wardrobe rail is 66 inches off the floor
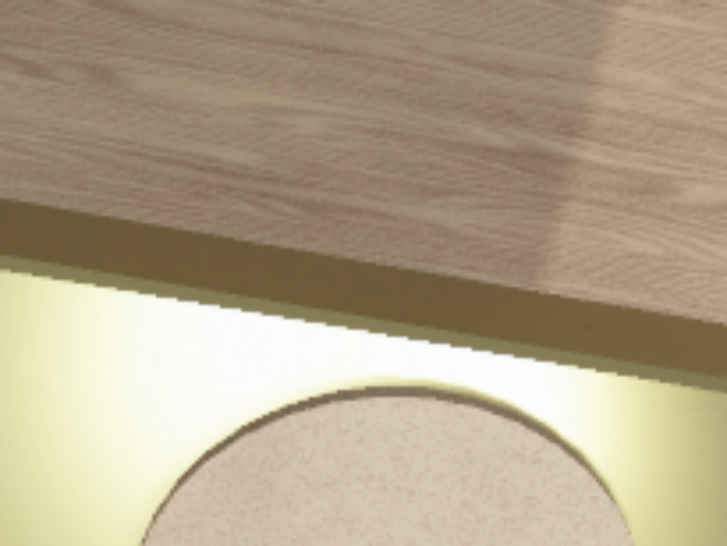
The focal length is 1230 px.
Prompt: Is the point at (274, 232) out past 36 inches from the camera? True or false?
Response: true

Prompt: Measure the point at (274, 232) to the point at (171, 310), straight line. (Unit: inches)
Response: 34 inches

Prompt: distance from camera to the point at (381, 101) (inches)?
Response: 41 inches

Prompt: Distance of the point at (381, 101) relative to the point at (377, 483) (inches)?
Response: 33 inches

